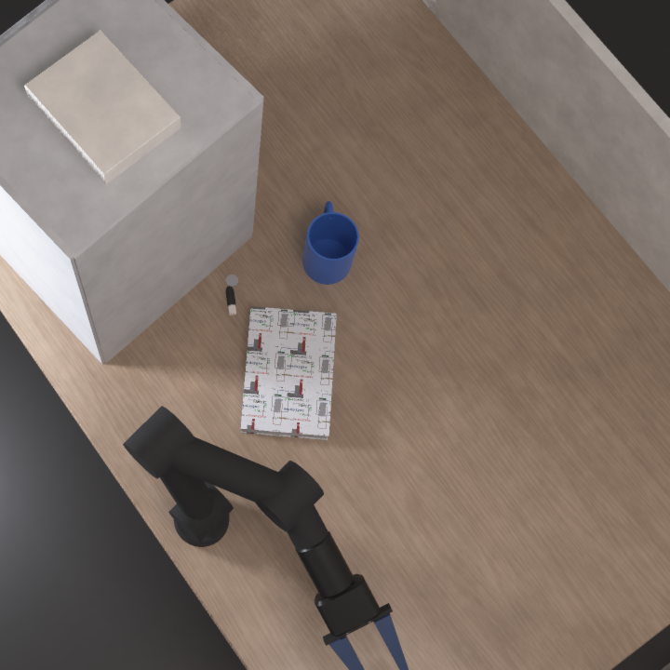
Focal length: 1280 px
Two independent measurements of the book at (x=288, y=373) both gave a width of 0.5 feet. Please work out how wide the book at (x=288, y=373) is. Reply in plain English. 0.5 feet
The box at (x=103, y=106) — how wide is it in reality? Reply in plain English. 0.6 feet wide.
